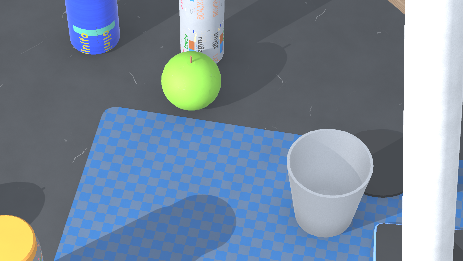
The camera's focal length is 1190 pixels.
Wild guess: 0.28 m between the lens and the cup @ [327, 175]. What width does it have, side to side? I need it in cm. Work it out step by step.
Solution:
Distance from the camera ≈ 124.6 cm
Endpoints: (286, 164), (361, 197)
Size in pixels = √((361 - 286)² + (197 - 164)²) = 82 px
Real size = distance from the camera × size in pixels / focal length = 124.6 × 82 / 1190 = 8.6 cm
